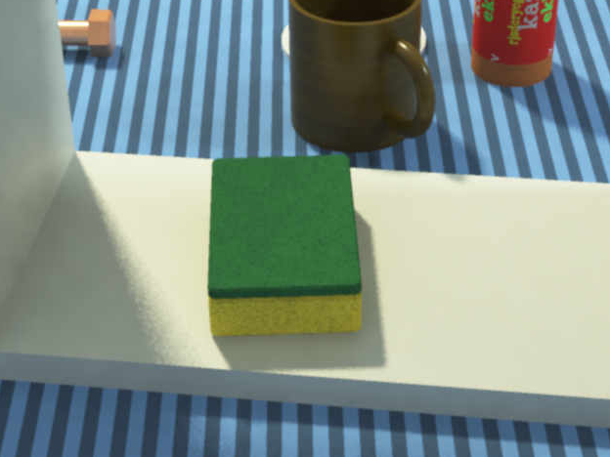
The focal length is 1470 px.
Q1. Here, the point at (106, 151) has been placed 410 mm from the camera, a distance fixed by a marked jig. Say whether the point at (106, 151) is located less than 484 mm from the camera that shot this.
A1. Yes.

